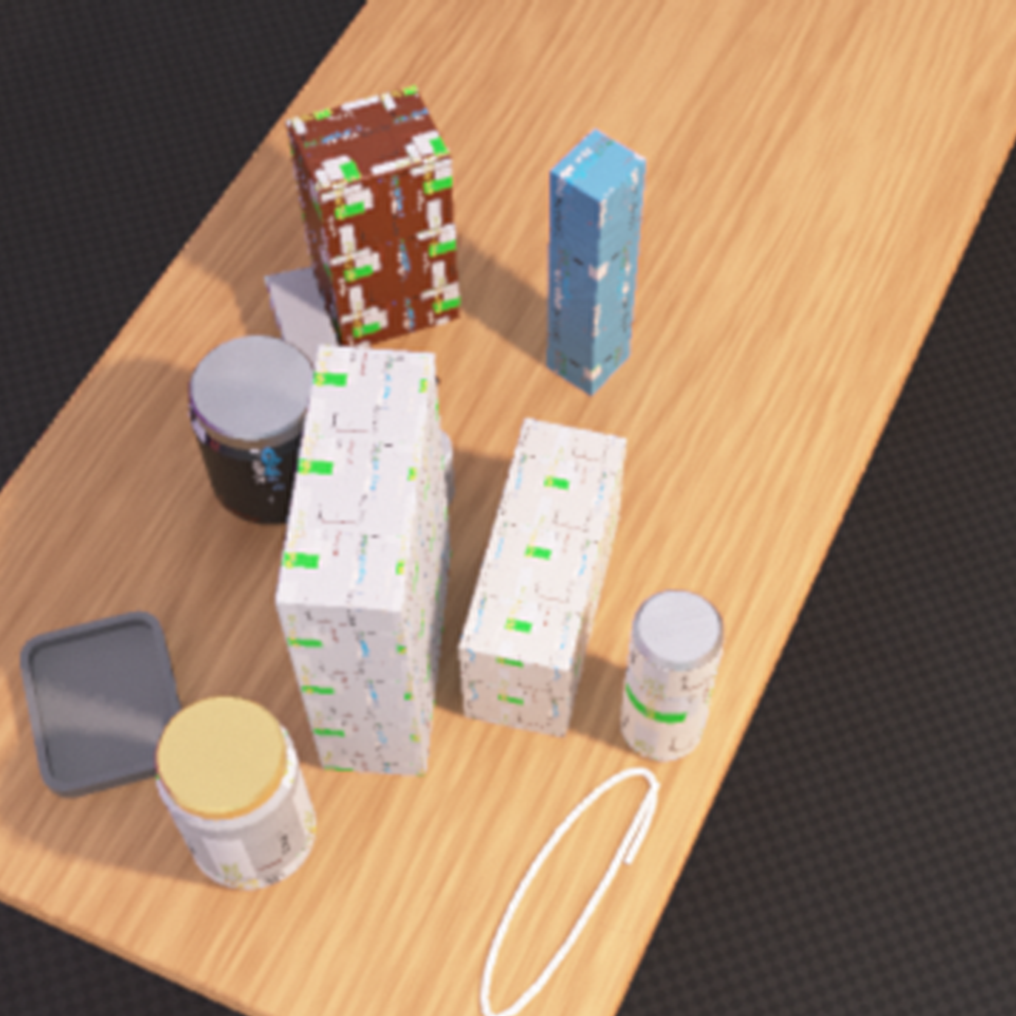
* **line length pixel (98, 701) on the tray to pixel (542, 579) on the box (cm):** 29.4
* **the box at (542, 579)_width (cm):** 7
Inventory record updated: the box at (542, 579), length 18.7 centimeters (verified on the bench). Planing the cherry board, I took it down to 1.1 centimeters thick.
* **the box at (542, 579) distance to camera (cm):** 97.6
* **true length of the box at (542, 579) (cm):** 18.7
